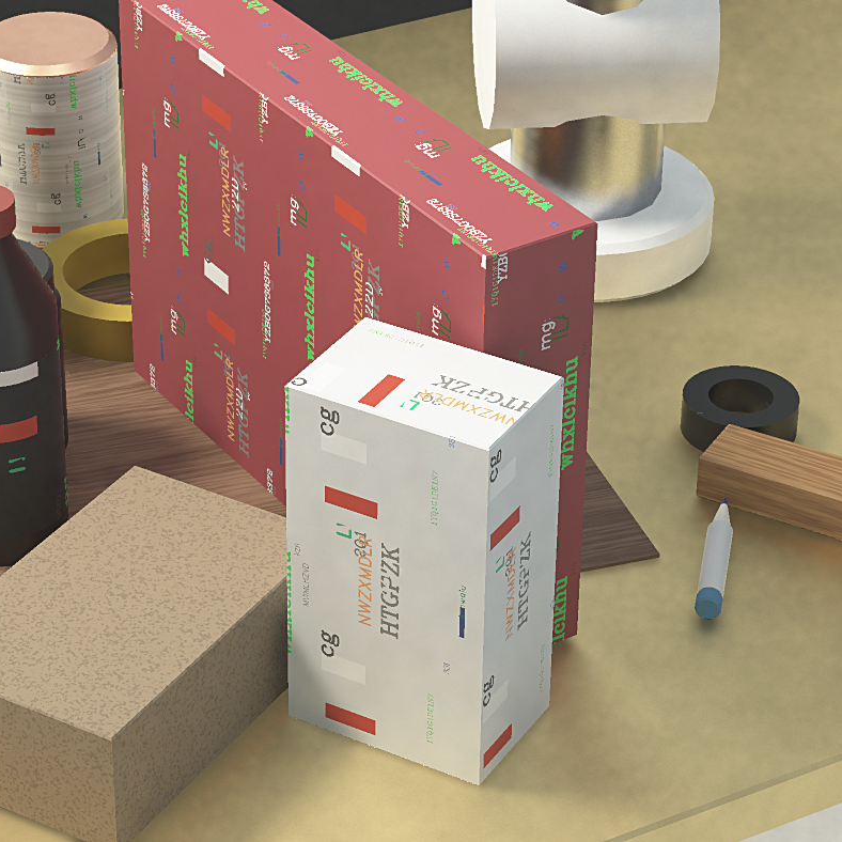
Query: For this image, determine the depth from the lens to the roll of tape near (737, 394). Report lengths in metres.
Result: 1.54 m
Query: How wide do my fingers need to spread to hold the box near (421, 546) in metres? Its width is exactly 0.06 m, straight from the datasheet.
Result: 0.06 m
